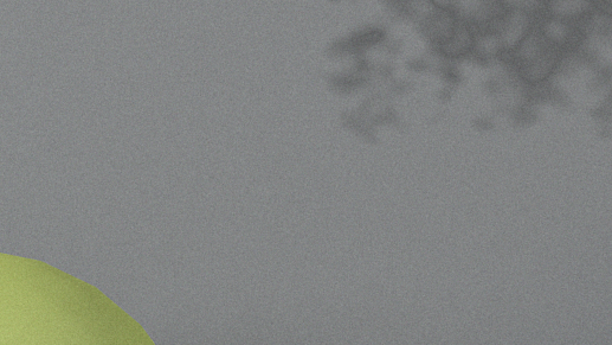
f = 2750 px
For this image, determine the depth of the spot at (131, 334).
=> 0.329 m
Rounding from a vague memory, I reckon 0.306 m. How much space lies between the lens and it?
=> 0.329 m
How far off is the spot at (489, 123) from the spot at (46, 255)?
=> 0.066 m
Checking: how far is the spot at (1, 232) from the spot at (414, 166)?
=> 0.059 m
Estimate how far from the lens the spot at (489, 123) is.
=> 0.396 m
